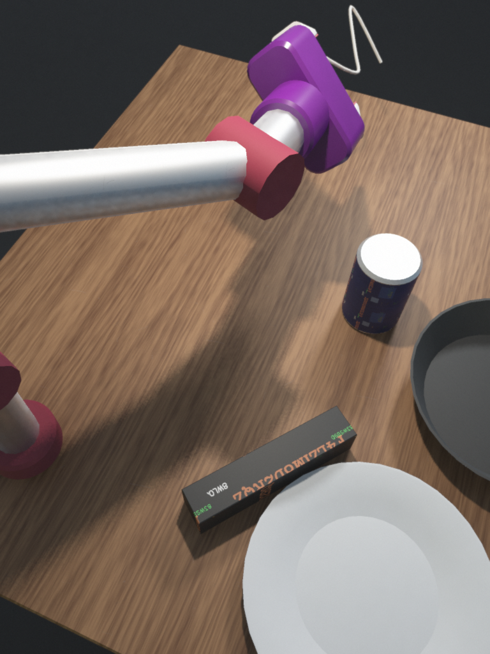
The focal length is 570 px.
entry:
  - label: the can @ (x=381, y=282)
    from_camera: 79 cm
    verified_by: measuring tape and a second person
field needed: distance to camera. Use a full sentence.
Measured from the camera, the can @ (x=381, y=282) is 79 cm away.
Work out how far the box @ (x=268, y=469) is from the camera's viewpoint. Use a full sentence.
The depth at the box @ (x=268, y=469) is 72.7 cm.
